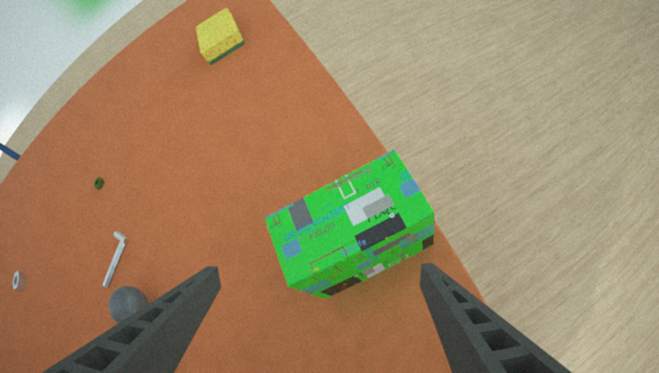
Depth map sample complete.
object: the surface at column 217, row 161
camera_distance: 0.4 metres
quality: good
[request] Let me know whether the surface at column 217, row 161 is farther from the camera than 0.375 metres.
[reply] yes
